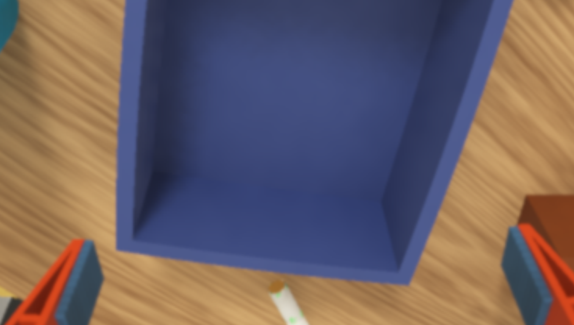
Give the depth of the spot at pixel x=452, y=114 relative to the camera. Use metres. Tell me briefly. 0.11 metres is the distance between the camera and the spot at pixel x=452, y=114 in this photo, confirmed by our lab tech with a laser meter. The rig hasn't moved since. Depth: 0.11 m.
